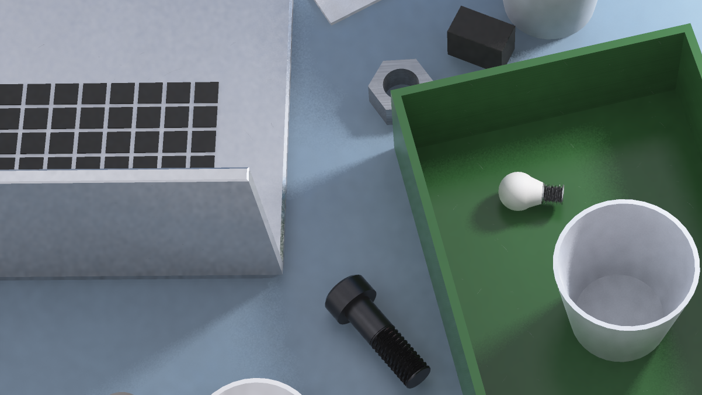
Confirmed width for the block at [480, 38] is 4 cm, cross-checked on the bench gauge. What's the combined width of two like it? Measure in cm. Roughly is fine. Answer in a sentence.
That would be 8 cm.
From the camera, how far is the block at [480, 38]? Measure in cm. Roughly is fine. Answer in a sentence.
It's 123 cm away.
